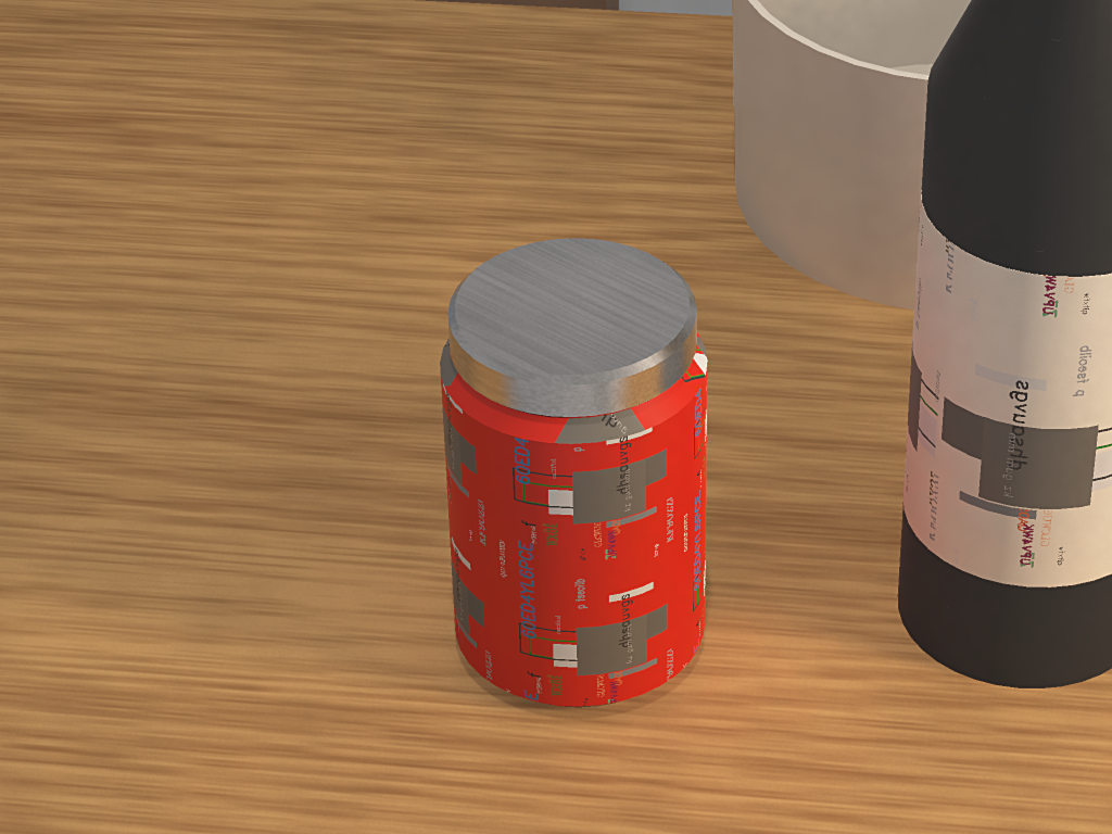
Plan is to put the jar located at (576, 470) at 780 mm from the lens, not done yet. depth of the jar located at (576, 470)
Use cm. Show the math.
Actual span ≈ 7.5 cm
Edges: (446, 472), (706, 472)
Apparent span = 706 − 446 = 260 px
Focal length ≈ 3100 px
Distance from the camera = focal length × actual span / apparent span = 3100 × 7.5 / 260 = 89.4 cm
